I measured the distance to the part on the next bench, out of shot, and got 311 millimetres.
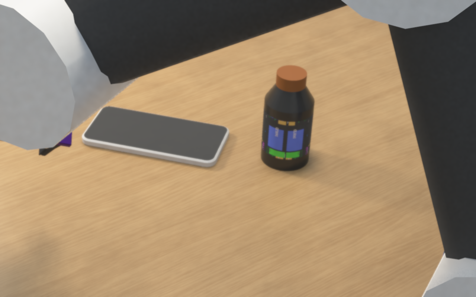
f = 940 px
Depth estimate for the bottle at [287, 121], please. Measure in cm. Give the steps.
True size: about 10.9 cm
Edge pixels: (283, 171), (292, 65)
Size in pixels = sqrt((292 - 283)^2 + (171 - 65)^2) = 106 px
Distance from the camera = focal length * true size / size in pixels = 940 * 10.9 / 106 = 96.7 cm
